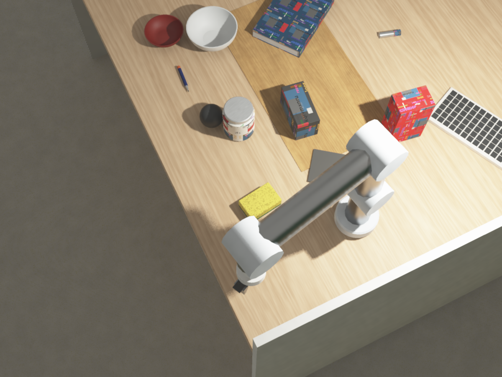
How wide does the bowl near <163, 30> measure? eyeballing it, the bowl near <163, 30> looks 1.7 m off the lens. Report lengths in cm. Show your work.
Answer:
Depth ~ 192.7 cm
Endpoints: (144, 31), (183, 31)
Apparent size = 183 - 144 = 39 px
Focal length ~ 650 px
Actual size = depth * apparent size / focal length = 192.7 * 39 / 650 = 11.6 cm
